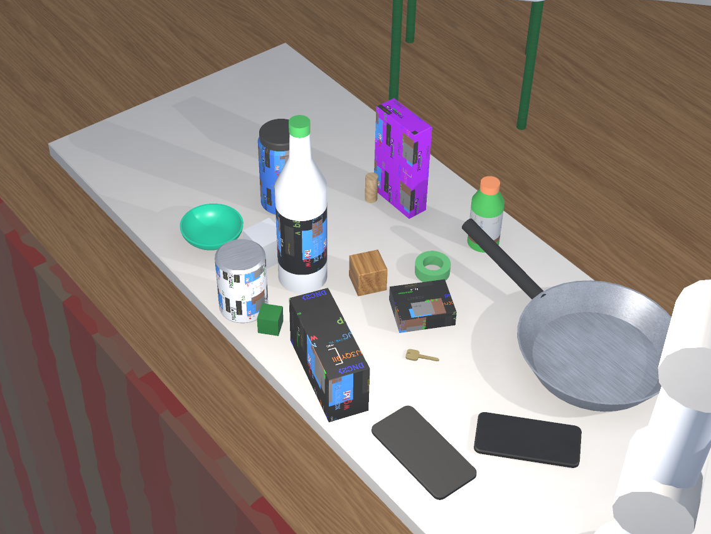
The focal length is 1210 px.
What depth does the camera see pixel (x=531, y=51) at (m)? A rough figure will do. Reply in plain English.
About 3.4 m from the camera.
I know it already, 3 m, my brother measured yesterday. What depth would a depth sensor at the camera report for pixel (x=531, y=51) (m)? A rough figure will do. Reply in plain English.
I'll go with the given 3 m.
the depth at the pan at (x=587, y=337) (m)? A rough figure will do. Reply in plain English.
1.6 m from the camera.
